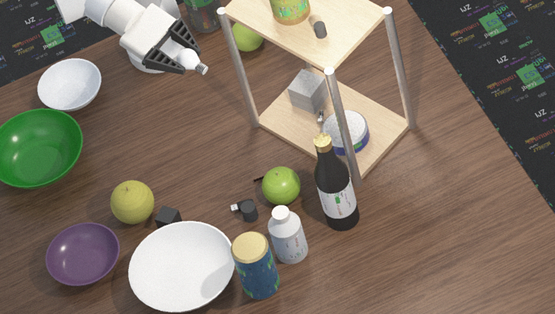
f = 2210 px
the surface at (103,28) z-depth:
521 cm
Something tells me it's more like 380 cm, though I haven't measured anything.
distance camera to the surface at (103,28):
521 cm
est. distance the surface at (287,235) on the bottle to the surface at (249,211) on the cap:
14 cm
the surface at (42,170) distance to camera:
412 cm
